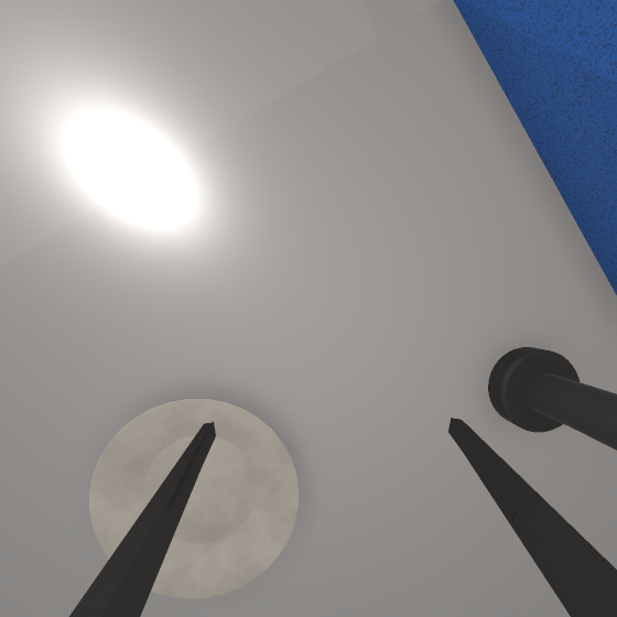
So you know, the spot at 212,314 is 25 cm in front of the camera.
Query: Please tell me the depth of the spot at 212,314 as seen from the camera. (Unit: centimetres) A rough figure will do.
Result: The stated value is 25 cm.
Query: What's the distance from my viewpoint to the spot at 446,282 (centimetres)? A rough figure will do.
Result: Depth: 26 cm.
